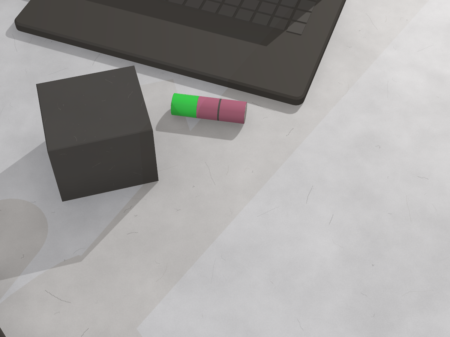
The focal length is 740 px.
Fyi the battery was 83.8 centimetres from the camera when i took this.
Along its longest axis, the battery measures 8.7 centimetres.
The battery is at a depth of 83.8 centimetres.
